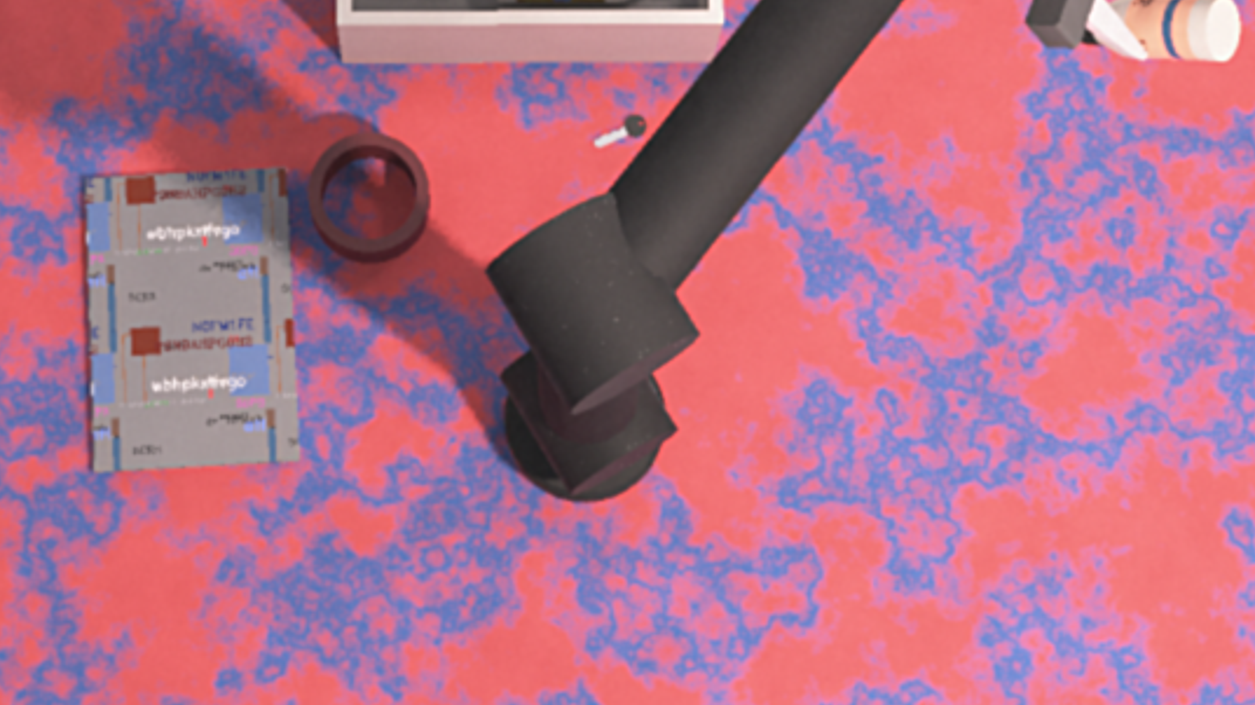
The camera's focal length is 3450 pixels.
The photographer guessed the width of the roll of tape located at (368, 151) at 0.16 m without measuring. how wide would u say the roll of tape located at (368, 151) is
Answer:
Roughly 0.1 m.
